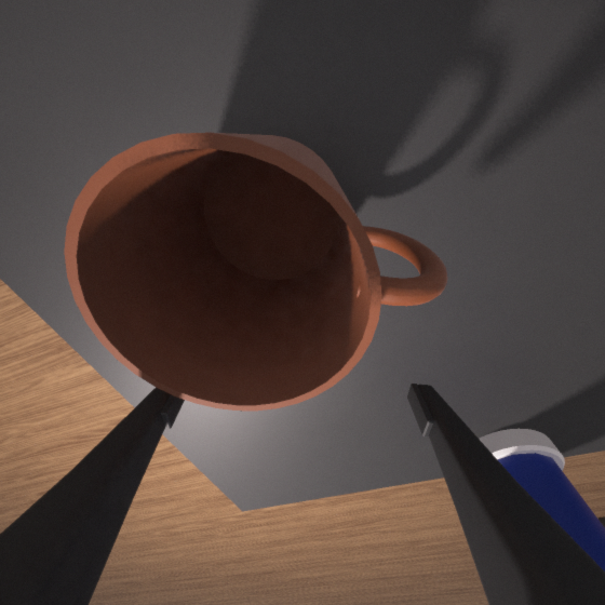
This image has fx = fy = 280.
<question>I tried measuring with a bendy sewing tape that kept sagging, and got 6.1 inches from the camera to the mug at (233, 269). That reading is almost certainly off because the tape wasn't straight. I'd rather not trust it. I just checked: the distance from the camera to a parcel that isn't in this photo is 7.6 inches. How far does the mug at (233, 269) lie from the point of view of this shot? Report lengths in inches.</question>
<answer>About 7.3 inches</answer>
